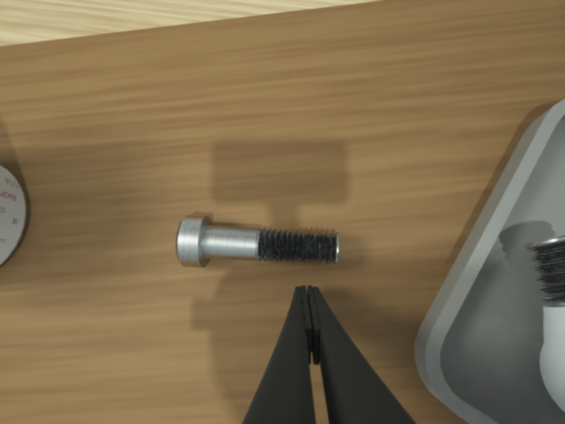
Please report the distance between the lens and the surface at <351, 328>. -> 18.3cm
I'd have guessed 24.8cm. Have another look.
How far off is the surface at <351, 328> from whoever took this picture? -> 18.3cm
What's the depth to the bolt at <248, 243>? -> 17.5cm
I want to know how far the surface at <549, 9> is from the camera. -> 20.8cm
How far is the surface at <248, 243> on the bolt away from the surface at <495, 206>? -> 11.2cm
